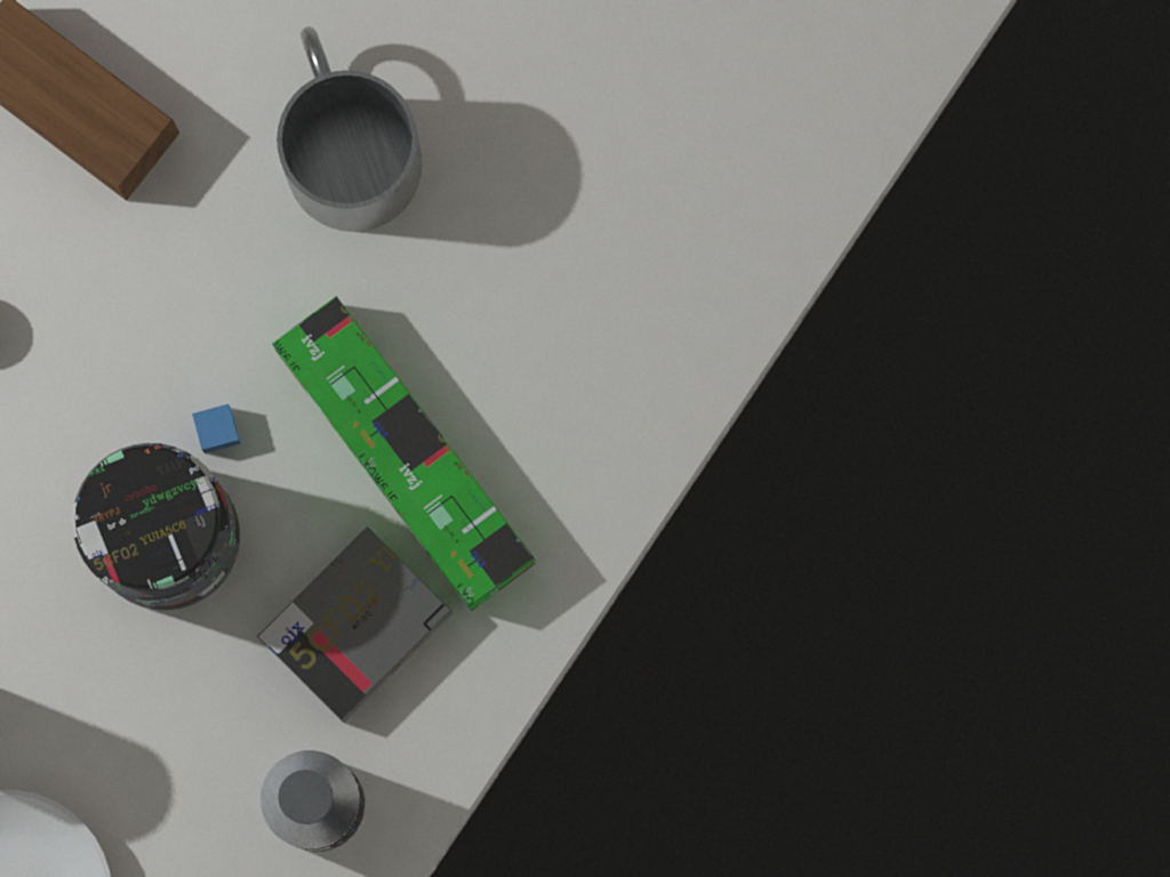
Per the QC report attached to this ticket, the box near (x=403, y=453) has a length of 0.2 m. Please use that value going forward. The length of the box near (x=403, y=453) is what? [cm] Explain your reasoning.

Actual span ≈ 20.0 cm, as given
No estimate is needed, so the answer is 20.0 cm.
